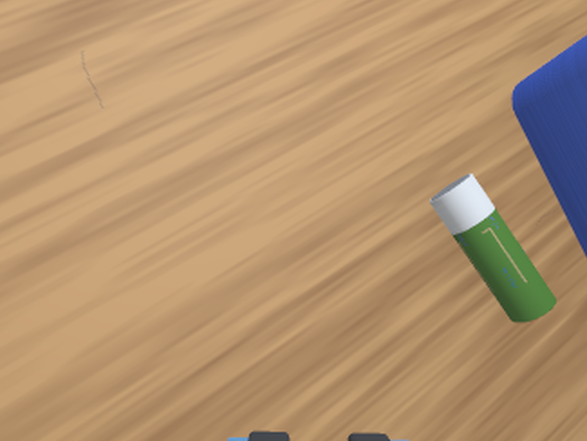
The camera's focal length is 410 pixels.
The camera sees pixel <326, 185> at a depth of 18.4 centimetres.
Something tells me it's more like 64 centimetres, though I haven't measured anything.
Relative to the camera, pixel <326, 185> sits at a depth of 18.4 centimetres.
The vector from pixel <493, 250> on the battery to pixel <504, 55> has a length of 11.5 centimetres.
